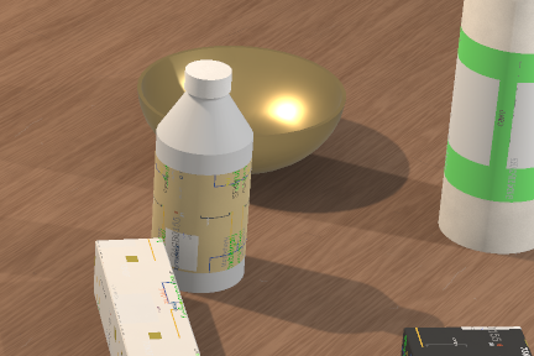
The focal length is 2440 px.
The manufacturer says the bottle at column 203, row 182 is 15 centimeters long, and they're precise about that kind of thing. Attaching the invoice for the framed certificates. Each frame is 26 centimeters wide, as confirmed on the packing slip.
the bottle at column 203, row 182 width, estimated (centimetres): 6
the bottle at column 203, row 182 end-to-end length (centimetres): 15
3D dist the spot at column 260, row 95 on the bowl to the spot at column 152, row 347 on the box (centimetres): 39
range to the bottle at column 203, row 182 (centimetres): 152
